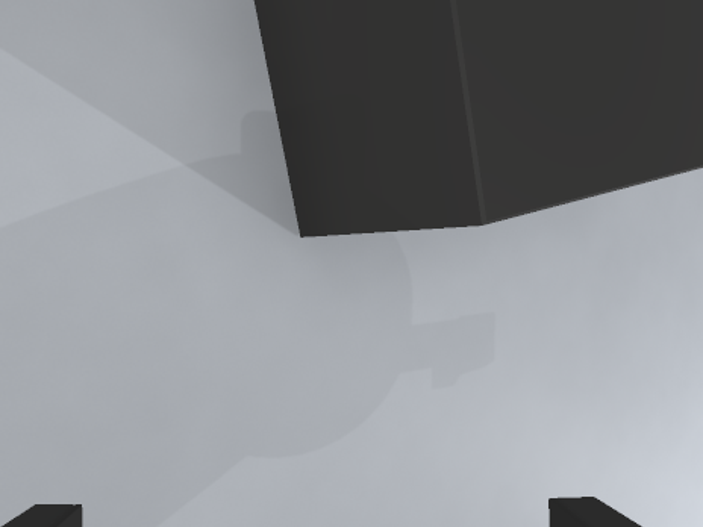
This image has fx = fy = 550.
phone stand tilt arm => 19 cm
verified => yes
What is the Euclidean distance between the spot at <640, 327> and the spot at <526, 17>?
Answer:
23.6 cm
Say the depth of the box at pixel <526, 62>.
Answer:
12.9 cm
